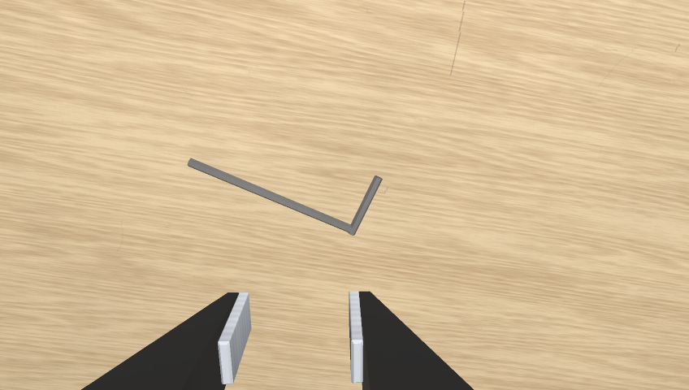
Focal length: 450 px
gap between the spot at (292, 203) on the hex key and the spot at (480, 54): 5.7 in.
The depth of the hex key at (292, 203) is 11.1 in.
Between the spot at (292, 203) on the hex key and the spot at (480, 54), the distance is 5.7 in.
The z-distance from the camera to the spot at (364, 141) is 10.9 in.
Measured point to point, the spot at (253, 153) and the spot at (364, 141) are 2.7 in apart.
